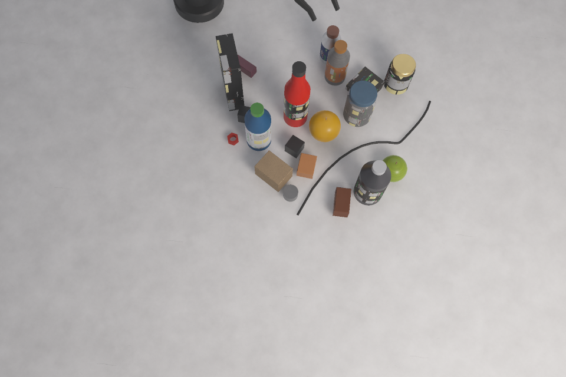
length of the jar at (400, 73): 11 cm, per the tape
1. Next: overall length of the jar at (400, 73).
11 cm.
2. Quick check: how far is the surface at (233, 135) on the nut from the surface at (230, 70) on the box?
20 cm.
